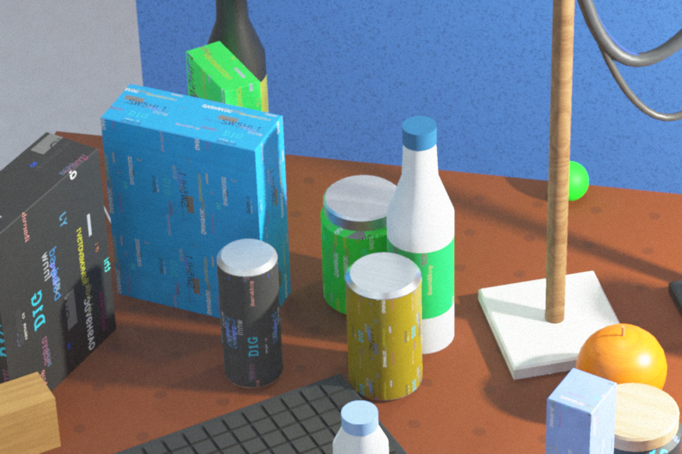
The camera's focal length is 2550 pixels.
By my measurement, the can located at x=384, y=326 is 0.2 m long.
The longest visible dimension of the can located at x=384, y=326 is 0.2 m.
